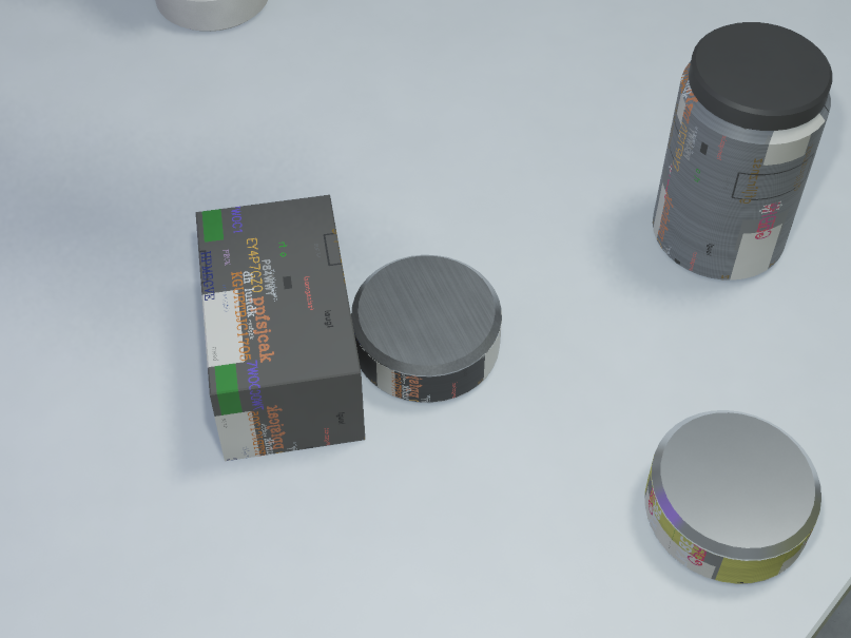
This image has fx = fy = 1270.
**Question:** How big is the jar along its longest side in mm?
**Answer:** About 155 millimeters.

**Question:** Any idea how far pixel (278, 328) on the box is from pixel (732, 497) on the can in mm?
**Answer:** About 246 millimeters.

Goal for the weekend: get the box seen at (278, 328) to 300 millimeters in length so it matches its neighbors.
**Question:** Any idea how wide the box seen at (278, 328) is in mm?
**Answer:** About 76 millimeters.

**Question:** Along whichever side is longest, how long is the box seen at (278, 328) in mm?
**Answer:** About 139 millimeters.

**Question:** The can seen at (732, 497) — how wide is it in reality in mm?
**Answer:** About 82 millimeters.

